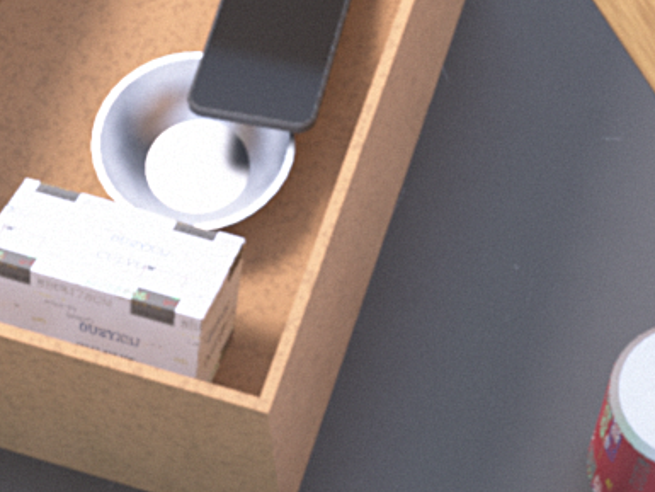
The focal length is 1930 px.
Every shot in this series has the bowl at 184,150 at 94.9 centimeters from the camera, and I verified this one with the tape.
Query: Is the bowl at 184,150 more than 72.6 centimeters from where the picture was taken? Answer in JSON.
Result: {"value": true}
